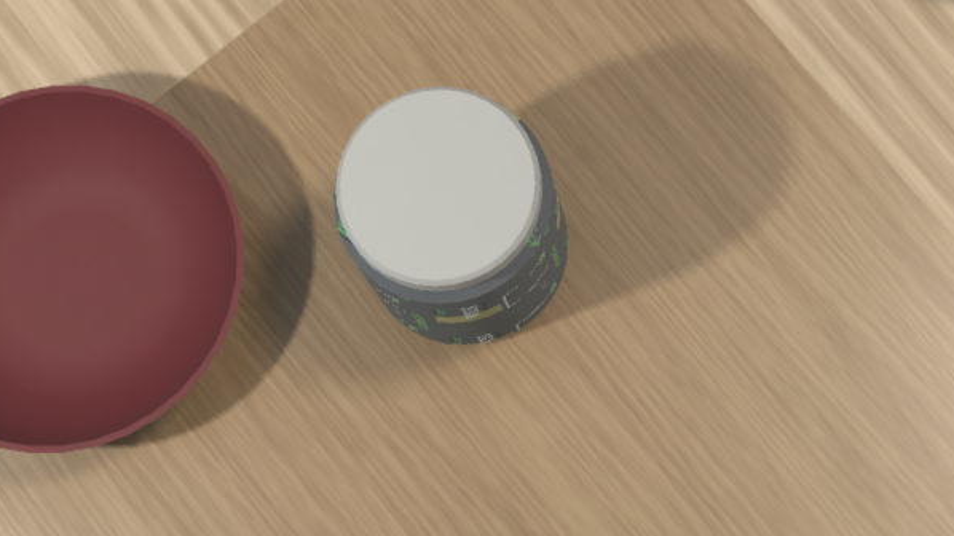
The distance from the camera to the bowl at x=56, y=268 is 1.227 metres.
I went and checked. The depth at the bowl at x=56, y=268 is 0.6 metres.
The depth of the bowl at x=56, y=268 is 0.6 metres.
